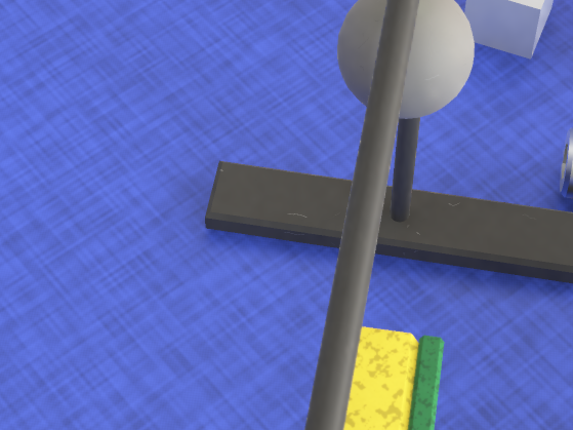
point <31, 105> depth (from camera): 68.6 cm.
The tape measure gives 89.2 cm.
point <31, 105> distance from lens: 89.2 cm.
